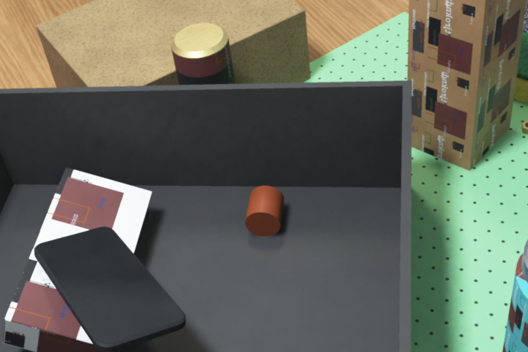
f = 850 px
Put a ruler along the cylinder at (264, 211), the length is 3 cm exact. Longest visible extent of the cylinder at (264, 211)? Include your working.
Actual size = 3.0 cm (as stated)
So the length is 3.0 cm.
